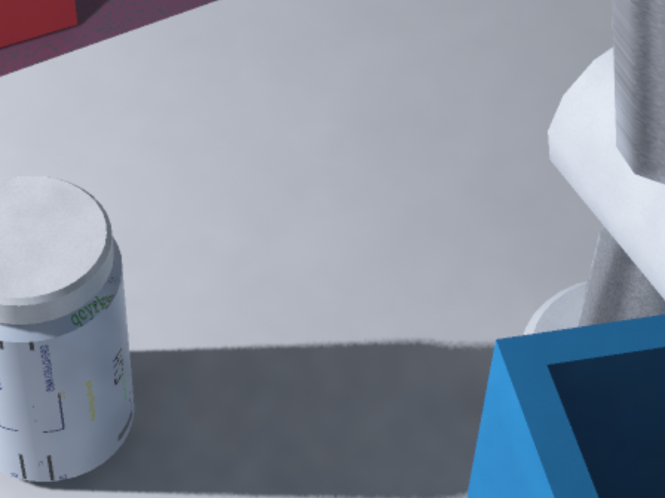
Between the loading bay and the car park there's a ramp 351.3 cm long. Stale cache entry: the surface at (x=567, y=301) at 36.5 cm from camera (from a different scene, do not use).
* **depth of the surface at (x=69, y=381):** 63.2 cm
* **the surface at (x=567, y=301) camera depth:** 71.6 cm
